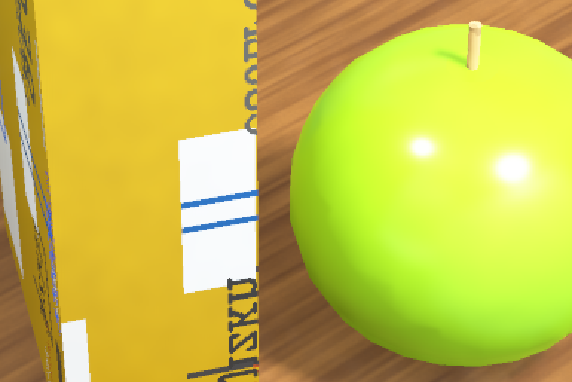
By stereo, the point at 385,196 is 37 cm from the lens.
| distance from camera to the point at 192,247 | 35 cm |
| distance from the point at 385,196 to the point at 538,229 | 3 cm |
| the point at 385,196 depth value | 37 cm |
